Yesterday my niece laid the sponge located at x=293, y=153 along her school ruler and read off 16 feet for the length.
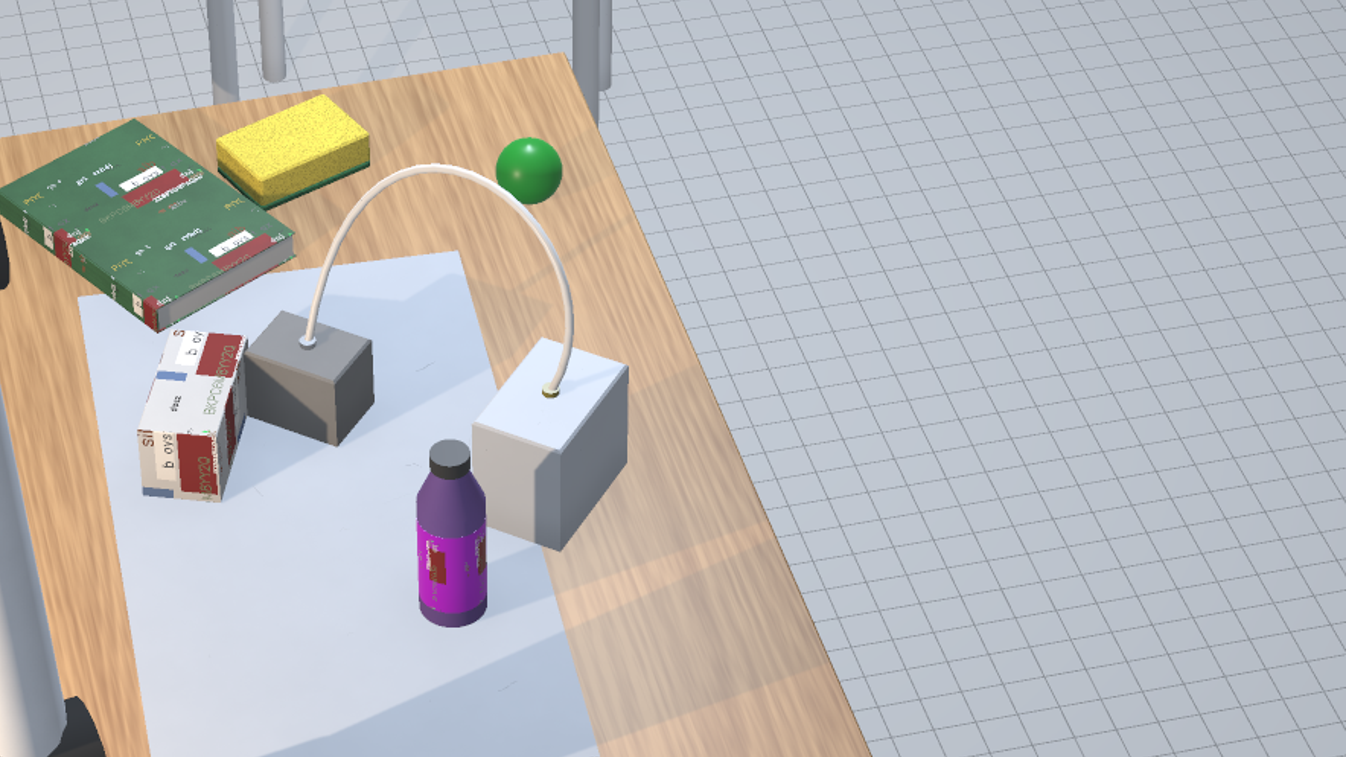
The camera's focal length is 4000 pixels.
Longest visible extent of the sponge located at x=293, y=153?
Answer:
About 0.4 feet, going by the photo. Is 16 feet a typo?
